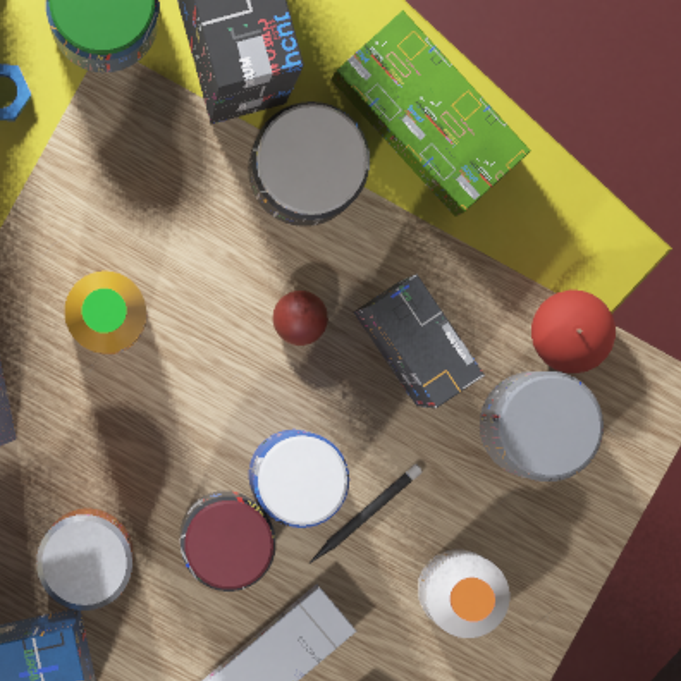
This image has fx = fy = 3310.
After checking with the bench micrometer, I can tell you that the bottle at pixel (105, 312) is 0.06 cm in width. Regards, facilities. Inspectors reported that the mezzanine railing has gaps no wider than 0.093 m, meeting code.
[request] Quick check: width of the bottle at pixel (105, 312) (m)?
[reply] I think there's been a mix-up: it looks like 0.06 m, not 0.06 cm.
